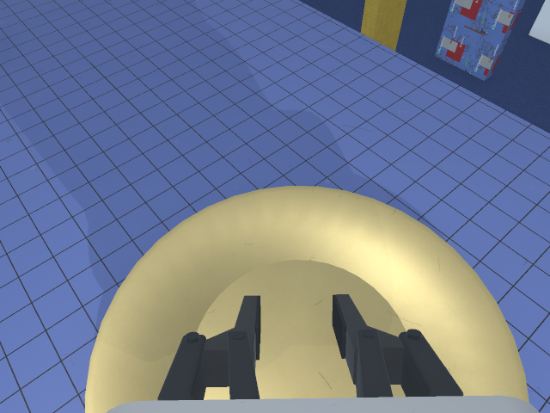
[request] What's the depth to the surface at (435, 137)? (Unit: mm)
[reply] 248
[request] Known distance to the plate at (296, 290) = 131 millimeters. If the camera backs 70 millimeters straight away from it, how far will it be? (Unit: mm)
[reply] 201
